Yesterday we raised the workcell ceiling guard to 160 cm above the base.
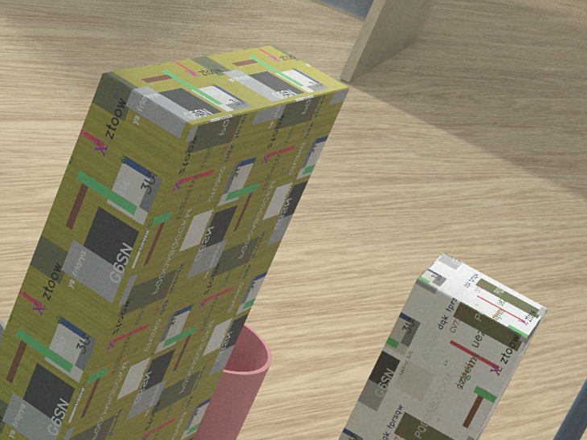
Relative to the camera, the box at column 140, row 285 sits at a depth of 80.9 cm.
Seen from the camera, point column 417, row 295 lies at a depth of 98.1 cm.
